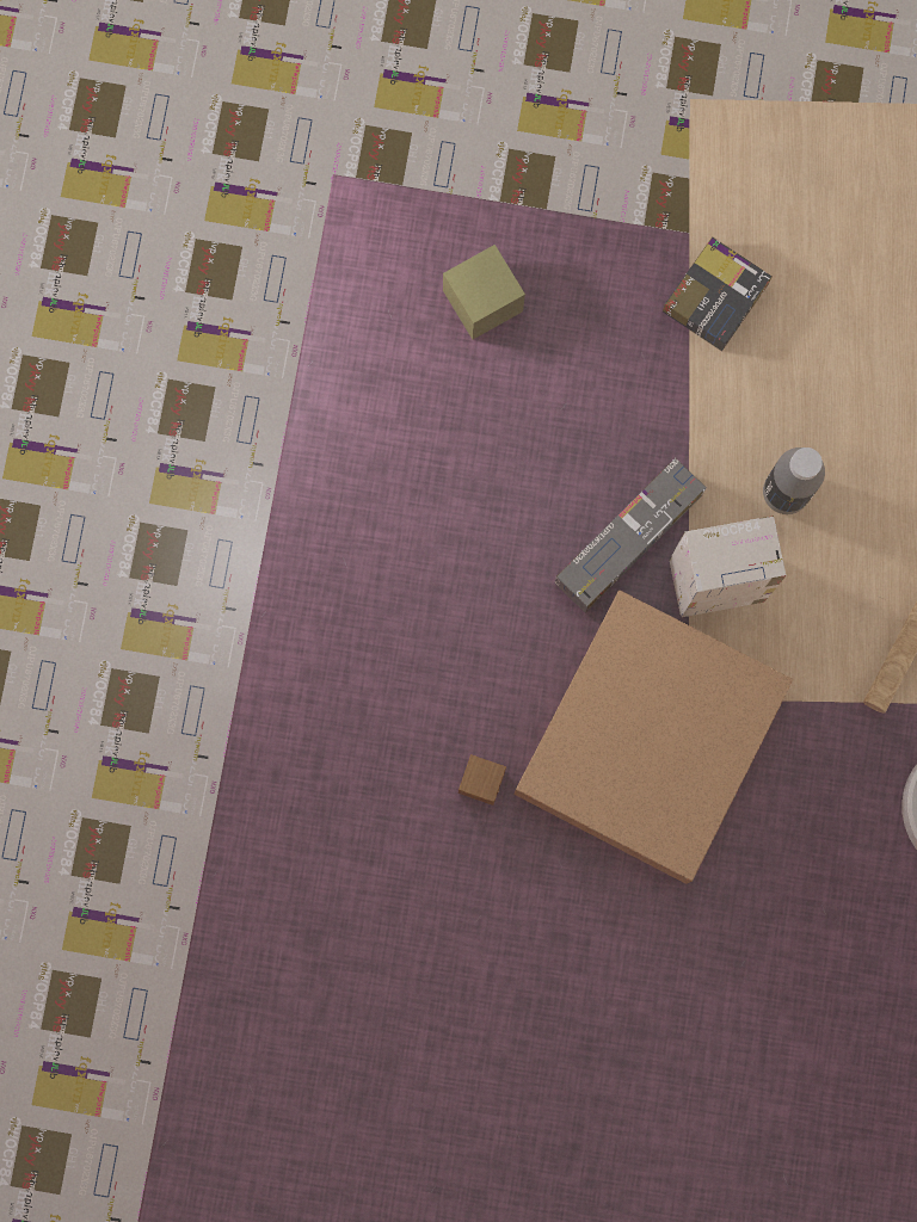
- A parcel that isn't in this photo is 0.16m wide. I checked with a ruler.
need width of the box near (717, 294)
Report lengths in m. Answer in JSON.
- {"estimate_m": 0.08}
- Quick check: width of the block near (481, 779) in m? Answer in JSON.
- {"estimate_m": 0.04}
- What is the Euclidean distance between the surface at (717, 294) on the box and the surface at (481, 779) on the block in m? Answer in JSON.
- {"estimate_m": 0.56}
